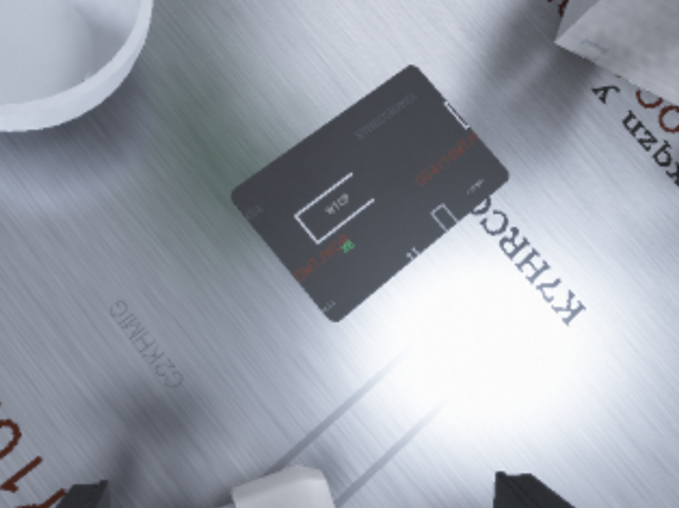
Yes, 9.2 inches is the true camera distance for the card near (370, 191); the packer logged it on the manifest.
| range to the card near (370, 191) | 9.2 inches |
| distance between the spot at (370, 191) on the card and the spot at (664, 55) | 5.7 inches |
